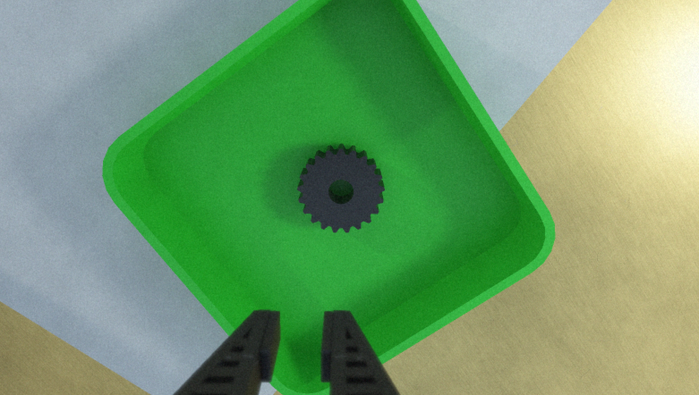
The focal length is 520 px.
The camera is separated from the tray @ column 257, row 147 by 309 mm.
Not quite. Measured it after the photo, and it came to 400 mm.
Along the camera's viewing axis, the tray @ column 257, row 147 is 400 mm out.
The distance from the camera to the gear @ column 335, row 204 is 389 mm.
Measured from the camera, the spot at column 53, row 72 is 389 mm away.
